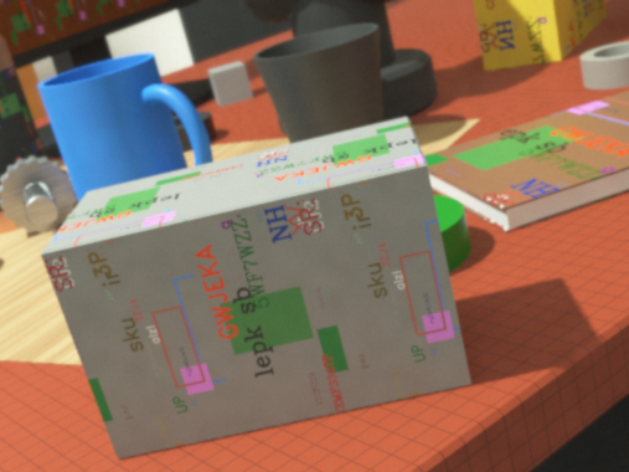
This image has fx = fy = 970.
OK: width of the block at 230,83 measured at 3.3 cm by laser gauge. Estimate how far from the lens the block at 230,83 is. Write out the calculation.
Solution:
Real span ≈ 3.3 cm (your figure)
Endpoints: (212, 88), (247, 79)
Apparent span = √((247 − 212)² + (88 − 79)²) = 36 px
Distance from the camera = focal length × real span ÷ apparent span = 970 × 3.3 ÷ 36 = 88.9 cm
